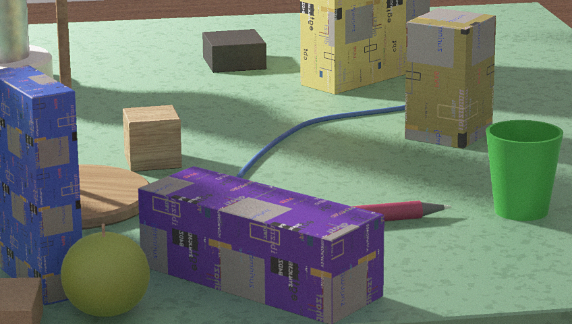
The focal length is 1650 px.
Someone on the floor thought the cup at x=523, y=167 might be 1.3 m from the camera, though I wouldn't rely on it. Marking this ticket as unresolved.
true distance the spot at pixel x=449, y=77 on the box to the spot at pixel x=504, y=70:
0.32 m
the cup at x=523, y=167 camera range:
1.48 m
